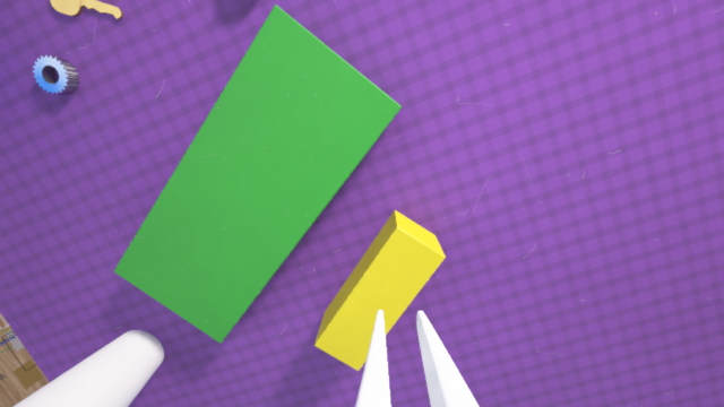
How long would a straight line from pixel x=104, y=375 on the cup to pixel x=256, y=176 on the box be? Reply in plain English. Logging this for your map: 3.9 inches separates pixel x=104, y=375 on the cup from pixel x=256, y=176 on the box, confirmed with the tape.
Based on your figure, 3.9 inches.
